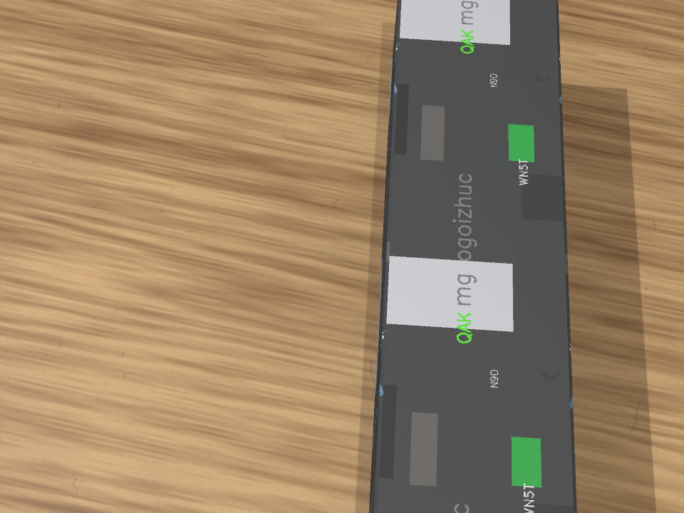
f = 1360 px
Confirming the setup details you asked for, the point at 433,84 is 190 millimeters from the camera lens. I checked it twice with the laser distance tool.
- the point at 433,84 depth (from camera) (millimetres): 190
